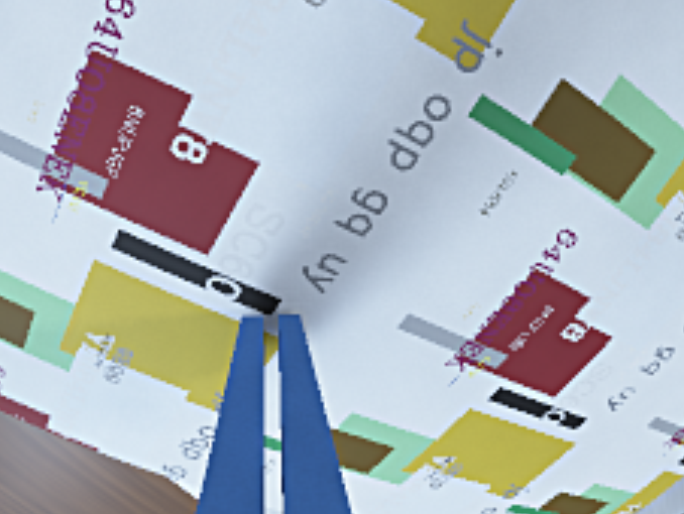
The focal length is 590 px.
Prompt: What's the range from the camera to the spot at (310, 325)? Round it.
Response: approx. 12 centimetres

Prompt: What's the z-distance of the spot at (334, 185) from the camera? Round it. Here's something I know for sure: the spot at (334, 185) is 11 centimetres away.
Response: 11 centimetres

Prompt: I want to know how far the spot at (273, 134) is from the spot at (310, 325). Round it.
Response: approx. 5 centimetres

